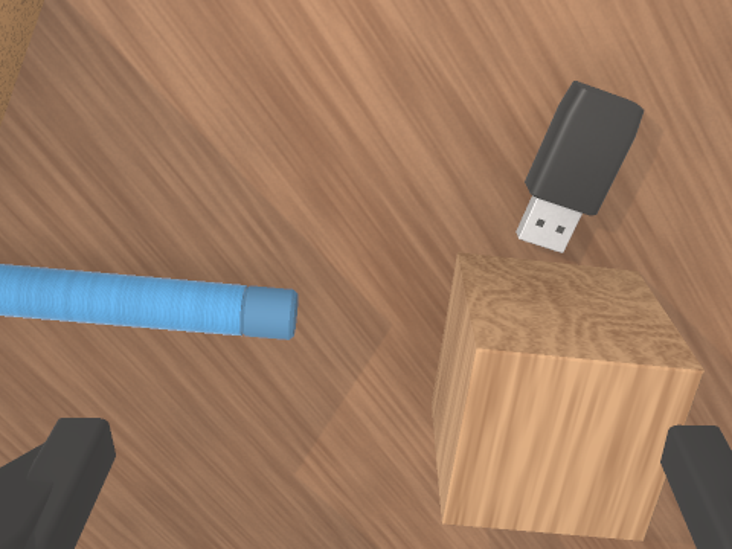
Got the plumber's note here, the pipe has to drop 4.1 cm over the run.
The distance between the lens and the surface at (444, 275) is 19.9 cm.
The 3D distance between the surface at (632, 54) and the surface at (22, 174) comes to 14.8 cm.
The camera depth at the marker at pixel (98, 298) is 19 cm.
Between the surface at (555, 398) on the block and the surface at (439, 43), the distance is 8.3 cm.
